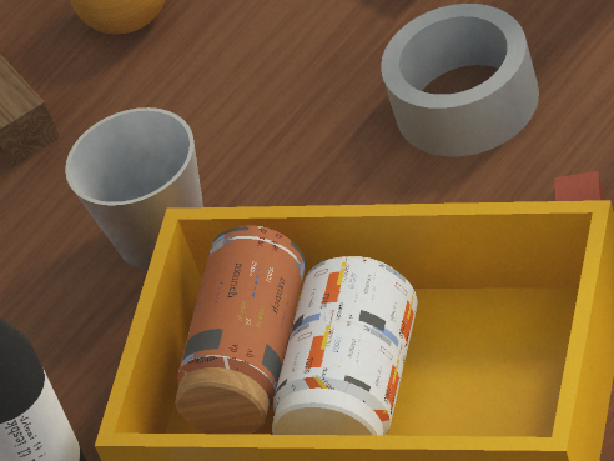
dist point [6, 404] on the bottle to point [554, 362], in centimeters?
35 centimetres.
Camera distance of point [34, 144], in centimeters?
215 centimetres.
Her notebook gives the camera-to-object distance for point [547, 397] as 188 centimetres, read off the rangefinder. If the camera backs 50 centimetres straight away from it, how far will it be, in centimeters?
238 centimetres.
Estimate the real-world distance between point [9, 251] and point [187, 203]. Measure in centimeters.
16 centimetres.
